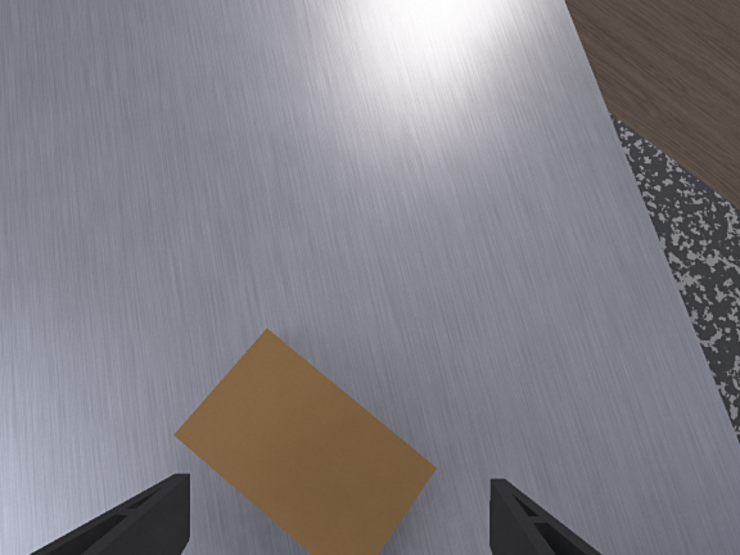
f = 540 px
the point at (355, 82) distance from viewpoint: 235 millimeters
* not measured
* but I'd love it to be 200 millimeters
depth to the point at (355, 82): 235 millimeters
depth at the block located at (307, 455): 169 millimeters
